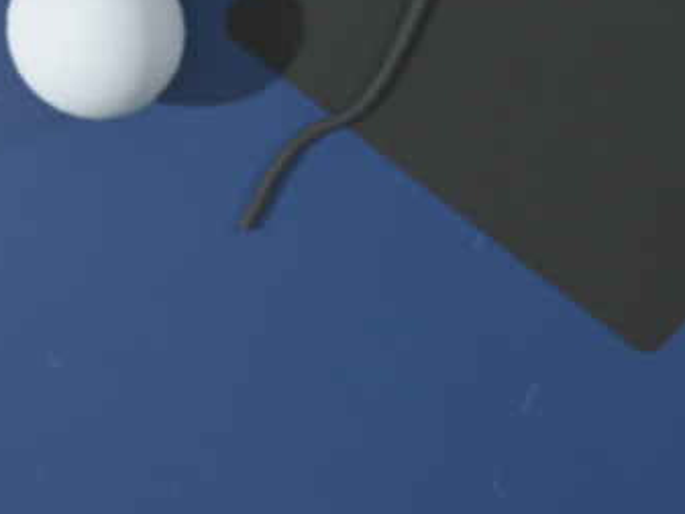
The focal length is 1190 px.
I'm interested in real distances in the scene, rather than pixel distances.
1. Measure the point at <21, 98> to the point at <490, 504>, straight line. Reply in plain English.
approx 23.9 cm
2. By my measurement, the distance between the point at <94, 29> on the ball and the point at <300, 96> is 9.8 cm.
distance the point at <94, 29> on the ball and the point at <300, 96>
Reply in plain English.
It's 9.8 cm, as stated.
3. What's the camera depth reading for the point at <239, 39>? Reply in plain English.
46.3 cm.
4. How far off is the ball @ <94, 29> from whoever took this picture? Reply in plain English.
The camera is 39.9 cm from the ball @ <94, 29>.
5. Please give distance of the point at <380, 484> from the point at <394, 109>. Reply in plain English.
Straight line: 16.4 cm.
